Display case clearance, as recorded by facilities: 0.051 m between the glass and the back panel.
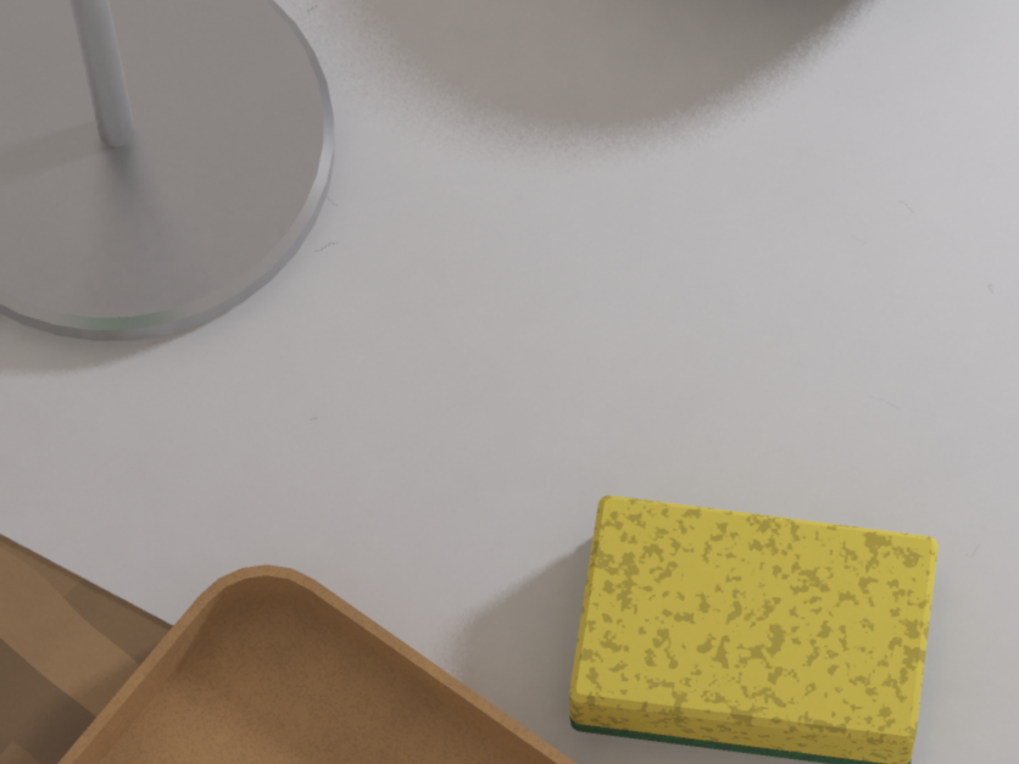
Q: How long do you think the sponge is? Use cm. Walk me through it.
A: Distance from the camera ≈ 137.4 cm
Endpoints: (582, 611), (924, 655)
Size in the image = √((924 − 582)² + (655 − 611)²) = 345 px
Focal length ≈ 4560 px
Actual size = distance from the camera × size in the image / focal length = 137.4 × 345 / 4560 = 10.4 cm
